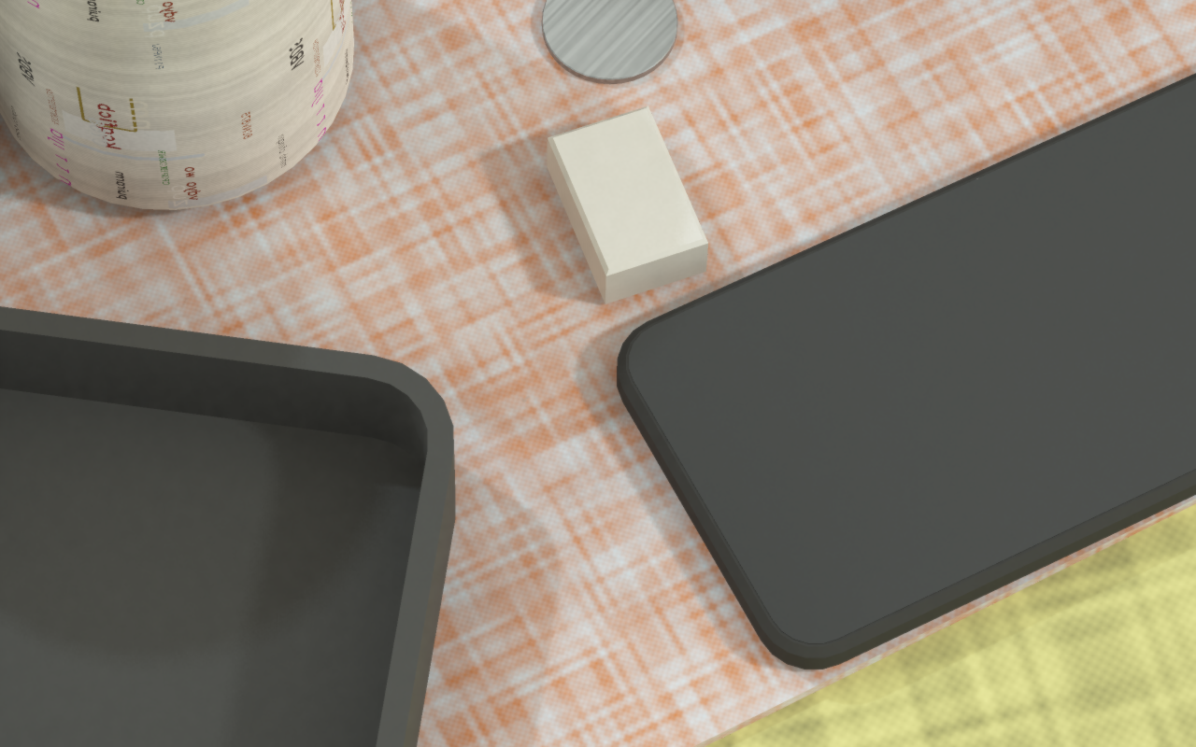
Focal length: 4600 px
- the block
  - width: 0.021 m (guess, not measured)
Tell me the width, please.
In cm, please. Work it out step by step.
Distance ≈ 82.5 cm
Edges: (573, 227), (681, 181)
Size in the image = √((681 - 573)² + (227 - 181)²) = 117 px
Actual size = distance × size in the image / focal length = 82.5 × 117 / 4600 = 2.1 cm
